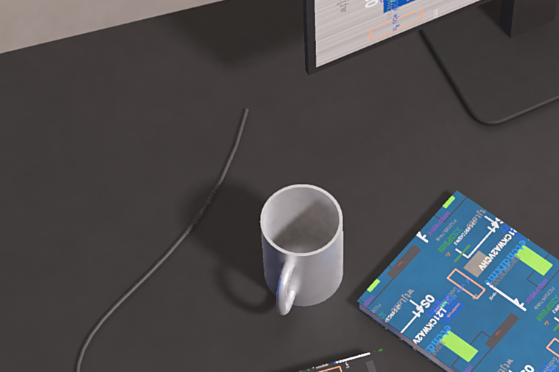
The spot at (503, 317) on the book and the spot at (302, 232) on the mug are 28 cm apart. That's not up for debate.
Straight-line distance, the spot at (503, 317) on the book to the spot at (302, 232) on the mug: 28 cm.
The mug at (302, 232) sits 292 cm from the camera.
